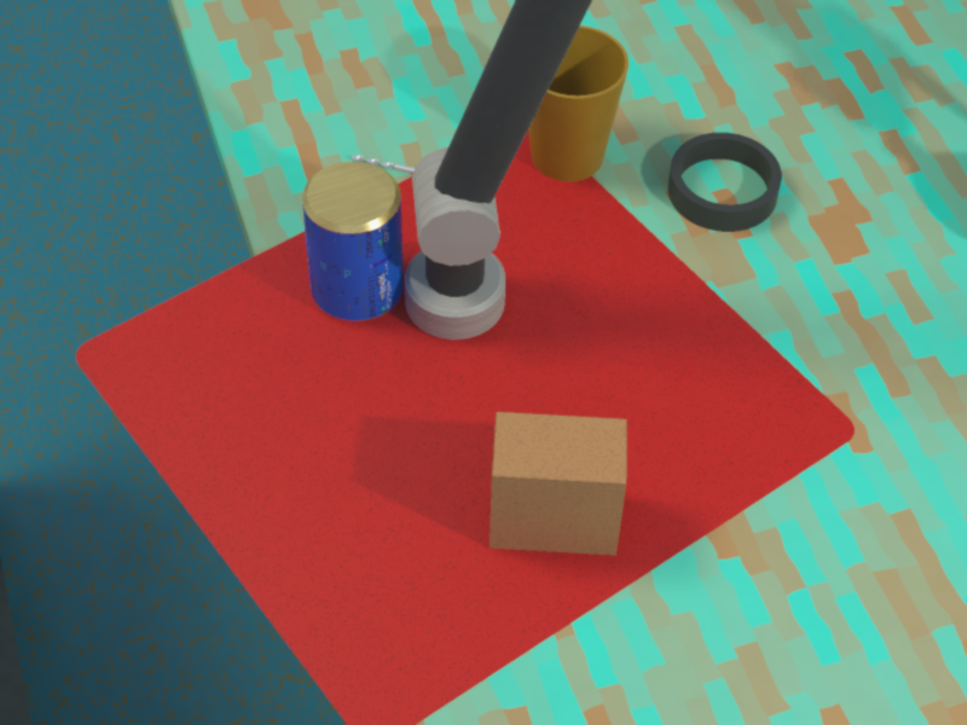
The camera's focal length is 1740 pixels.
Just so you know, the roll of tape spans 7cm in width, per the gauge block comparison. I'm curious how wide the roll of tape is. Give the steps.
Actual span = 7.0 cm, as given
There's nothing to calculate: the width is 7.0 cm.
